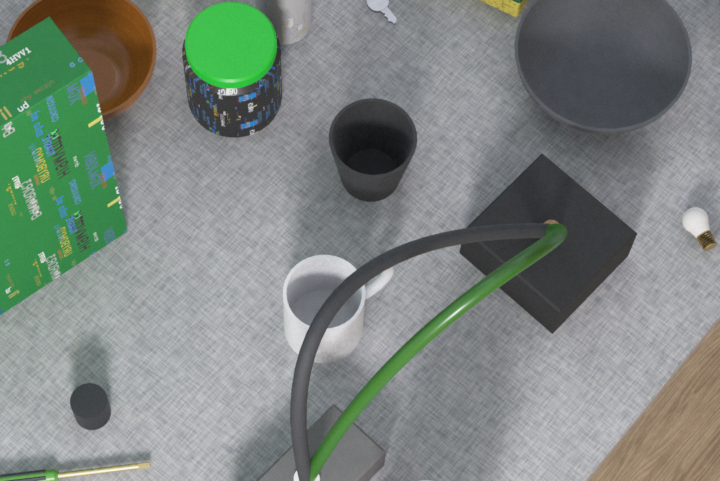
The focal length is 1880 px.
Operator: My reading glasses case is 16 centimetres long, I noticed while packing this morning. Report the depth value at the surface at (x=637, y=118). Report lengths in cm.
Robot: 173 centimetres
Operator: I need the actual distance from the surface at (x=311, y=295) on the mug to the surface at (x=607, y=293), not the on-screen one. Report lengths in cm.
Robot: 26 centimetres
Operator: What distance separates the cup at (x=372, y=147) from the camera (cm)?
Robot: 172 centimetres
